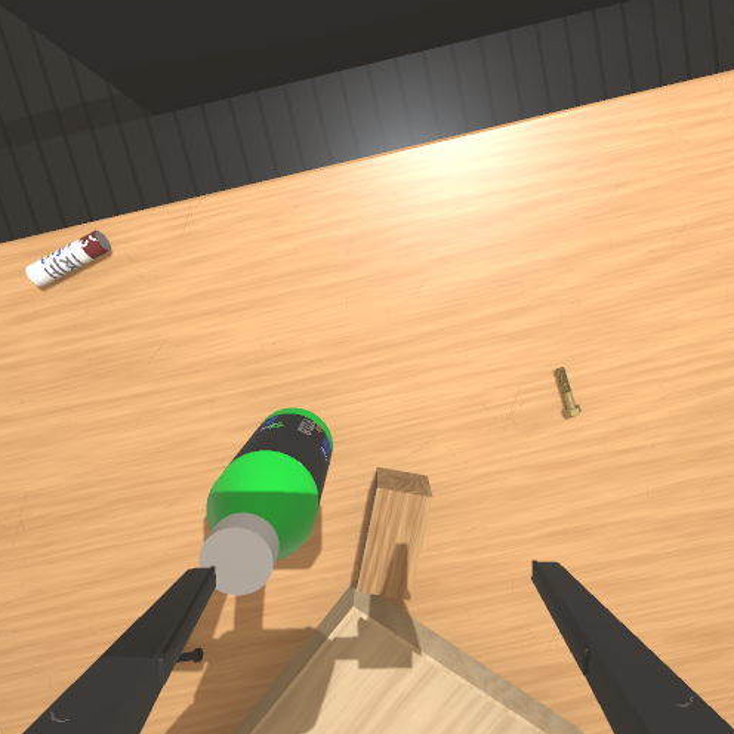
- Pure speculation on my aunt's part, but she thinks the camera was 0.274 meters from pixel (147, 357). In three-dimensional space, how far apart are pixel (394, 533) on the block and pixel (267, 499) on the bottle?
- 0.122 meters
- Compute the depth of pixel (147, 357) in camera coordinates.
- 0.348 meters
